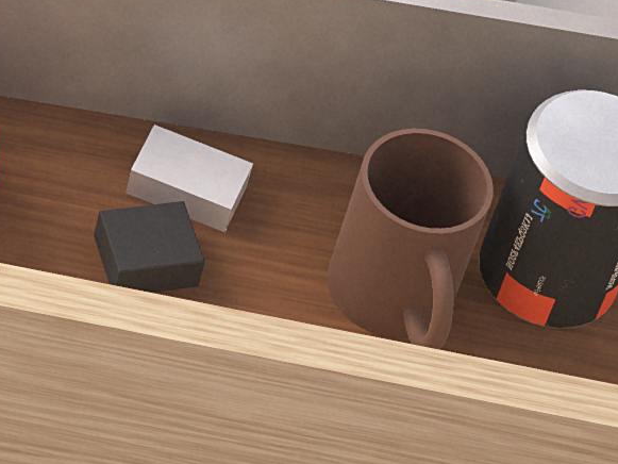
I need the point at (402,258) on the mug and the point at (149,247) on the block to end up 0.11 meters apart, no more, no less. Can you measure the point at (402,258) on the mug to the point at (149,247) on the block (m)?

~0.13 meters

